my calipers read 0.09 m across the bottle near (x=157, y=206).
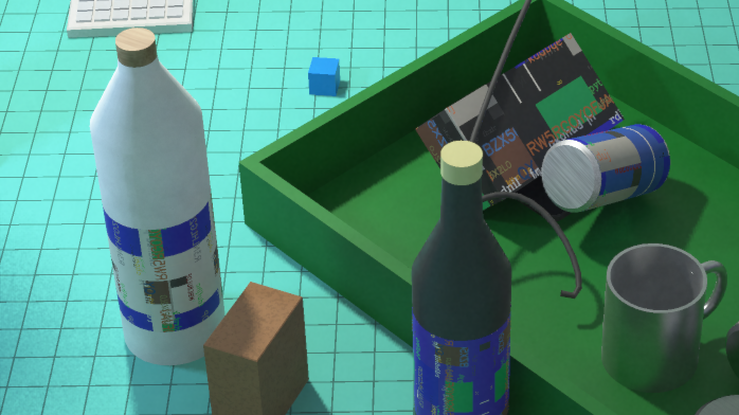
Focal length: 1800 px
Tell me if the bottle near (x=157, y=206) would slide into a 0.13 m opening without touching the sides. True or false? true
